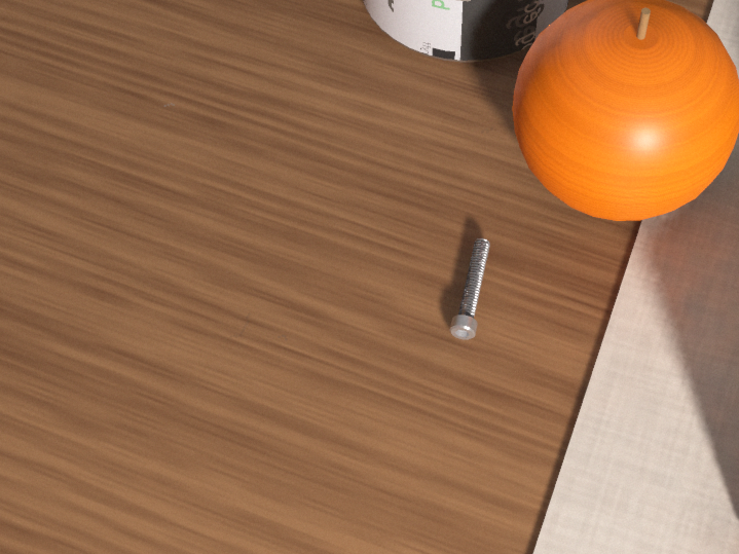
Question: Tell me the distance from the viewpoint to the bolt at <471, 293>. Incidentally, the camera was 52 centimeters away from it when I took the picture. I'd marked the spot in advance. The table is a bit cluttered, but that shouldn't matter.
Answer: 52 centimeters.

